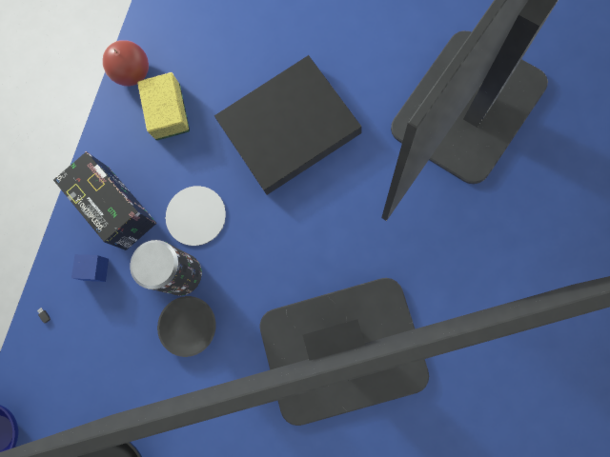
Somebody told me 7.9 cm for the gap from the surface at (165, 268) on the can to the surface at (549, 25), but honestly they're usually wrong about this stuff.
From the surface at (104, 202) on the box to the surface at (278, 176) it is 26 cm.
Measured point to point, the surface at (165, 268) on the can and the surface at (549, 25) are 71.3 cm apart.
